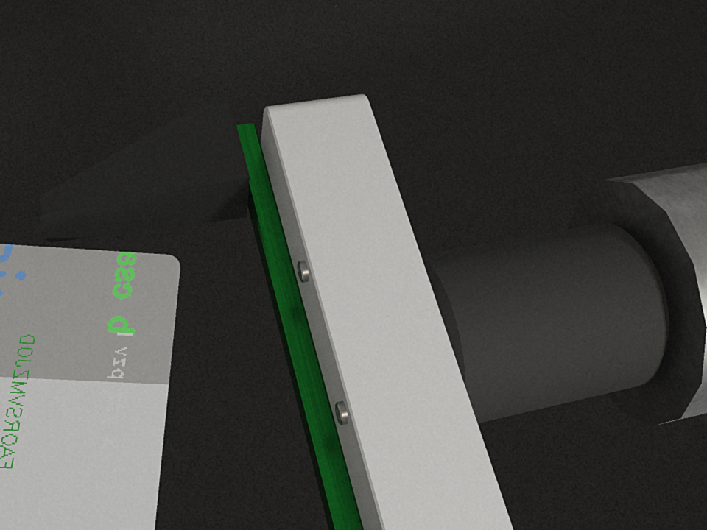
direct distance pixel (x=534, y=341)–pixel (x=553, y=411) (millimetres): 1034
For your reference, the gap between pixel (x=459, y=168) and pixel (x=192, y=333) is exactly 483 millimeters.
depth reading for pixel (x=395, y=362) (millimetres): 188
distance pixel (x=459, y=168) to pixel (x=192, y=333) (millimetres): 483
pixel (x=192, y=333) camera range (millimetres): 1252
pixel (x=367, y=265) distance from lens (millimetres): 198
